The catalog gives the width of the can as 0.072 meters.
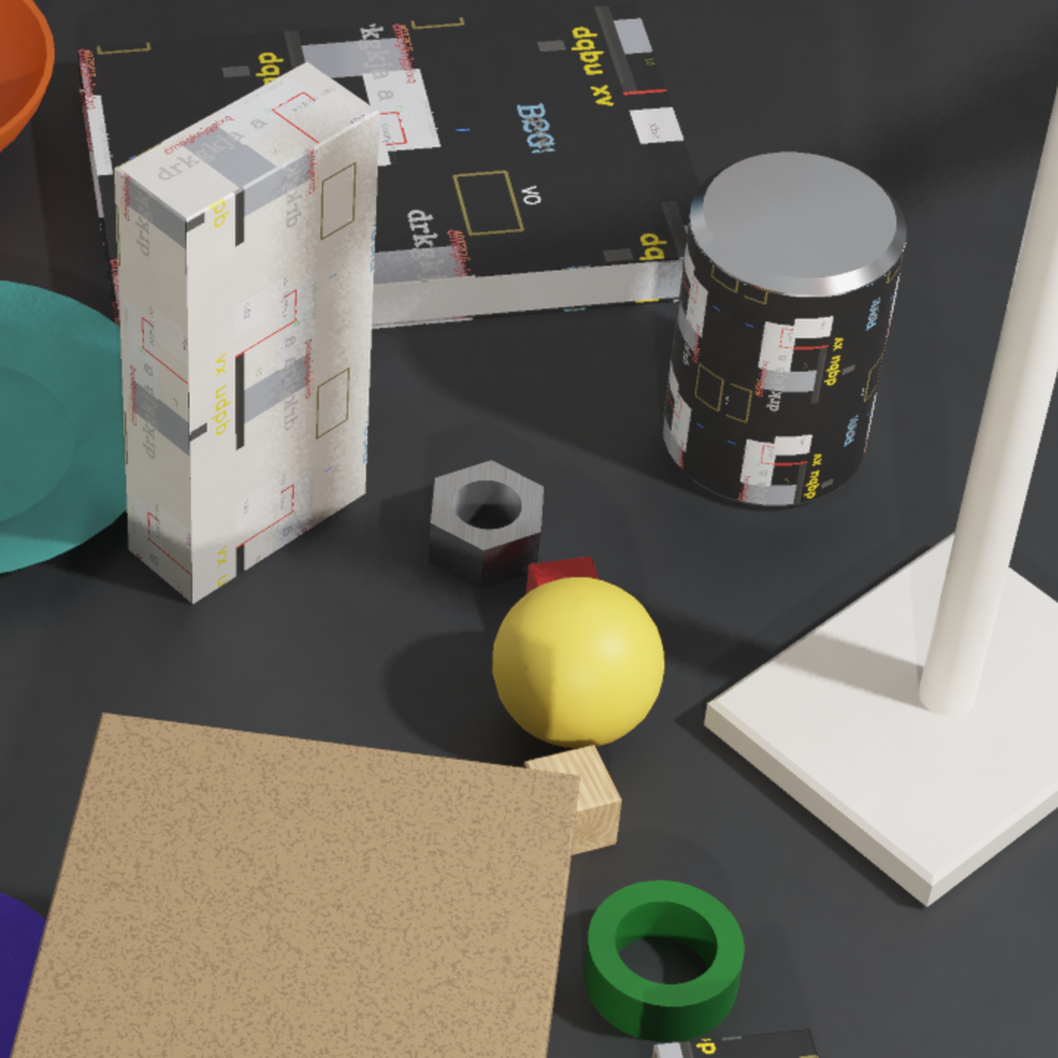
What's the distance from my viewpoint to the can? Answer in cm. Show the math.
Physical size ≈ 7.2 cm (given)
Endpoints: (676, 315), (884, 343)
Size in pixels = √((884 - 676)² + (343 - 315)²) = 210 px
Focal length ≈ 3220 px
Distance = focal length · physical size / size in pixels = 3220 · 7.2 / 210 = 110.4 cm
